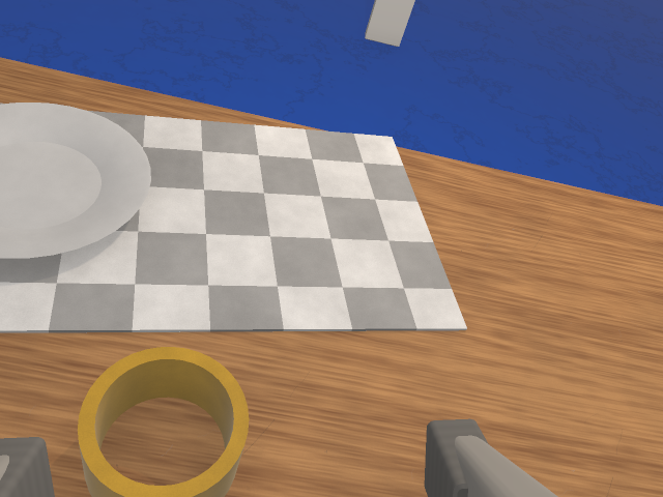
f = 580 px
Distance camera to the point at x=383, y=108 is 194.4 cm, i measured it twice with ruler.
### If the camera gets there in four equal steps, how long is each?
48.6 cm.

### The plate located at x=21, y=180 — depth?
46.9 cm.

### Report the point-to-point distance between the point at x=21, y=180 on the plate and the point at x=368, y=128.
145.5 cm.

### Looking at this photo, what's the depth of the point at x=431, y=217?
57.4 cm.

